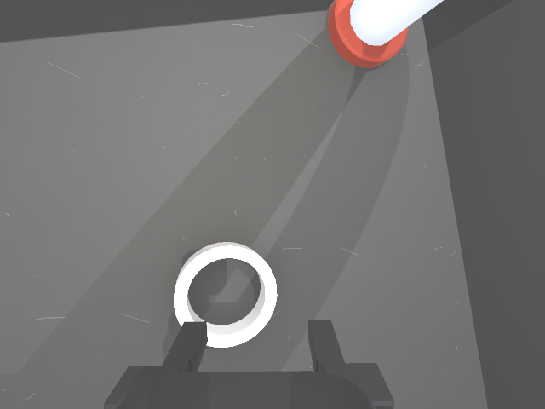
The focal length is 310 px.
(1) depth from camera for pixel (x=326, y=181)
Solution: 0.346m.
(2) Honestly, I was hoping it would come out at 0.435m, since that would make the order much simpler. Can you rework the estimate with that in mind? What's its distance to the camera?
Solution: 0.346m.
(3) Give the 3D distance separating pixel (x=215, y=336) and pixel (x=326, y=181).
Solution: 0.199m.
